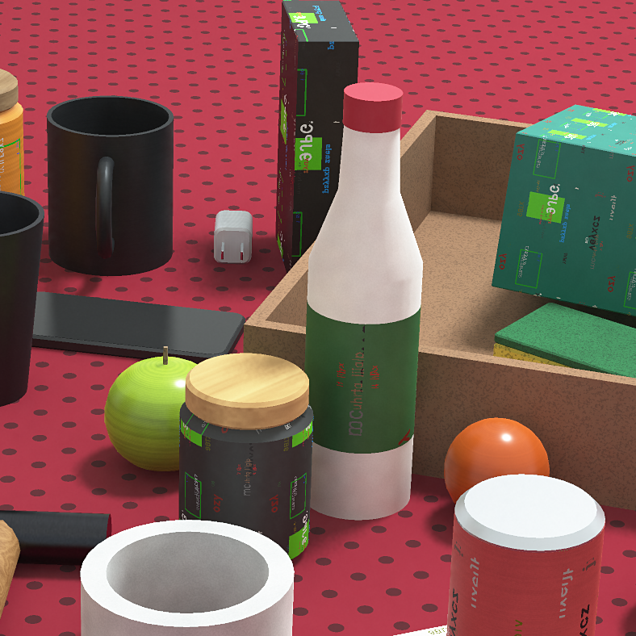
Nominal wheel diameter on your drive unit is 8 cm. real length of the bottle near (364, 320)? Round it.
That's around 24 cm.
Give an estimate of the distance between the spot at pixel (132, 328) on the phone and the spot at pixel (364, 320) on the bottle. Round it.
It's about 28 cm.
